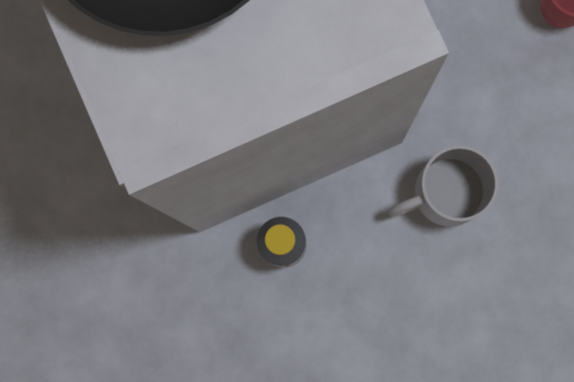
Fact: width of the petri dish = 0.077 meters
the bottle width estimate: 0.05 meters
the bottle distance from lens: 1.22 meters
